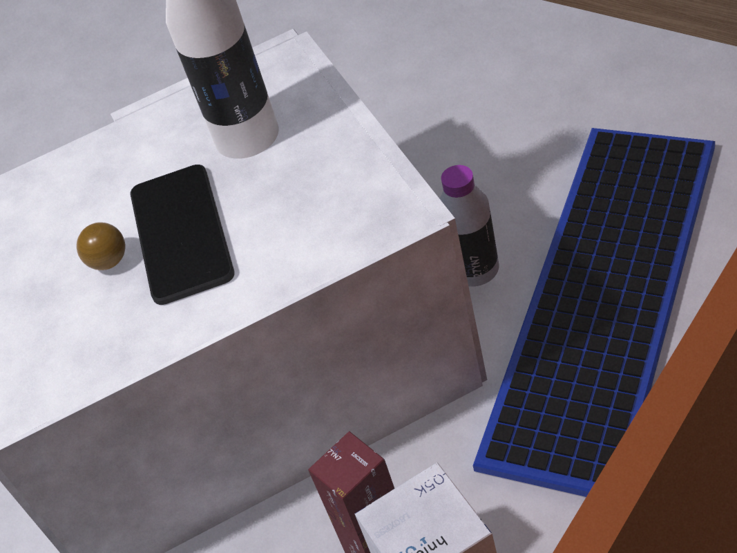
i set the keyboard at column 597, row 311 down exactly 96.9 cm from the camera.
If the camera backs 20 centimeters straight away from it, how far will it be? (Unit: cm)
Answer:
116.9 centimeters
